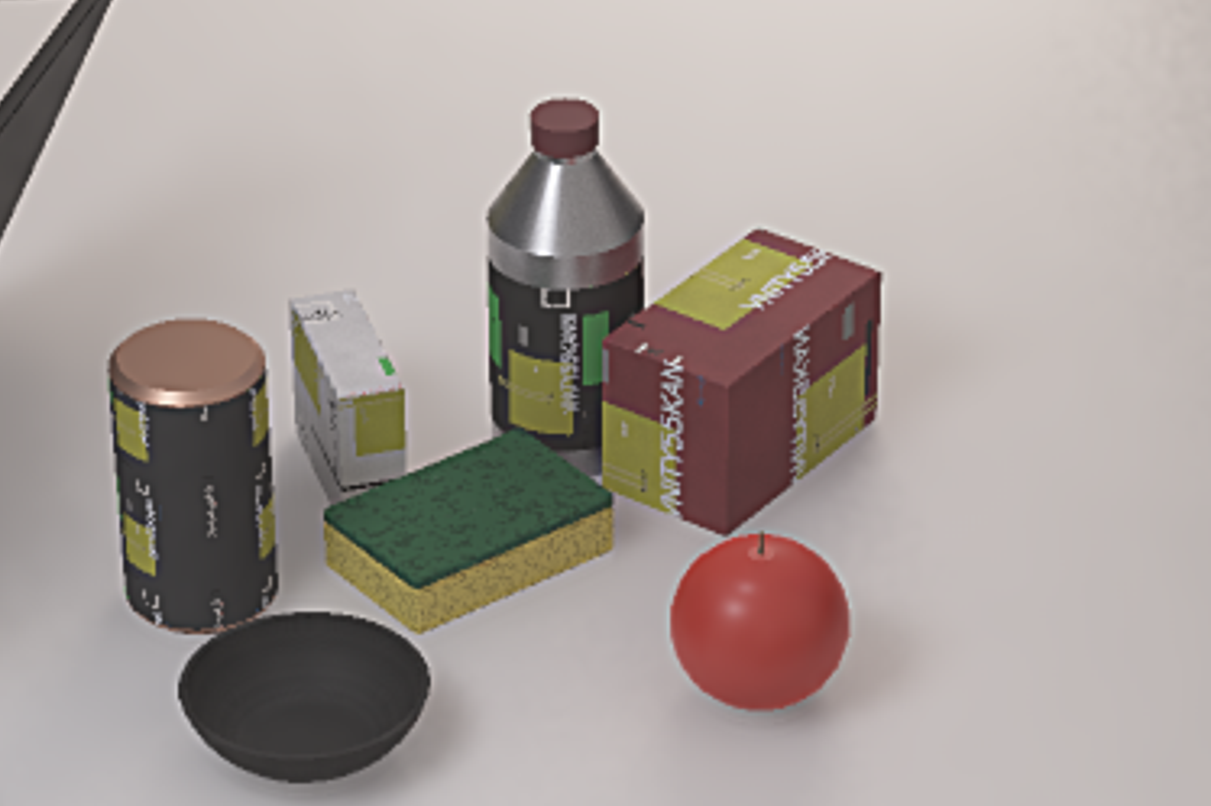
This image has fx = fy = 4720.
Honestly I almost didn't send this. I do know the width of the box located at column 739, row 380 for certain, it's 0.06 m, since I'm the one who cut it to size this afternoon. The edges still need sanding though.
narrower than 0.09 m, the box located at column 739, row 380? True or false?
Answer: true
